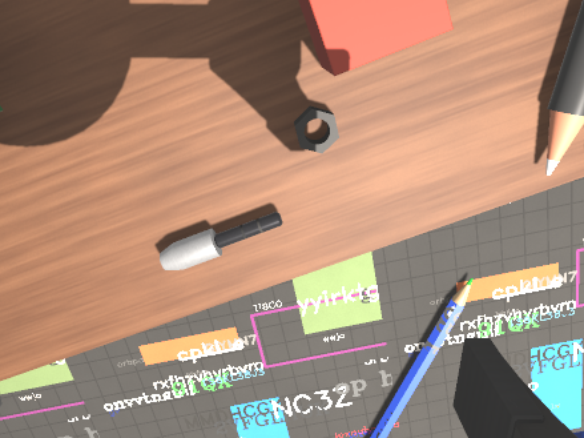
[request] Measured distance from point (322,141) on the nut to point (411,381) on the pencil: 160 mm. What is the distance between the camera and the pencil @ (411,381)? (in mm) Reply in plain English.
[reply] The camera is 295 mm from the pencil @ (411,381).
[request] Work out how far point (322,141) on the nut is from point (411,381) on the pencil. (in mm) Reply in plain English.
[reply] That's given as 160 mm.
